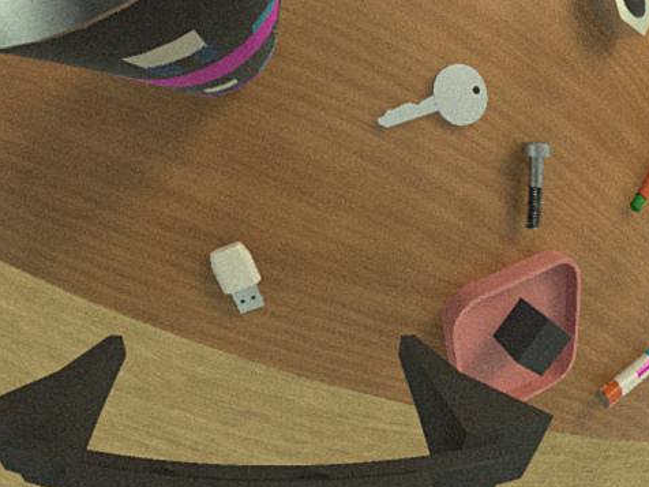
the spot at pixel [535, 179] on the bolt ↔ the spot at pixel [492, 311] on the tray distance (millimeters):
74
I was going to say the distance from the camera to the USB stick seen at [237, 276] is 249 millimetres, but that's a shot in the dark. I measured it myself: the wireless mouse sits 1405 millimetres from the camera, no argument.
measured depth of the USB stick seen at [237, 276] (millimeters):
165
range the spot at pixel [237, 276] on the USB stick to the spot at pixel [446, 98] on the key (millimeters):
121
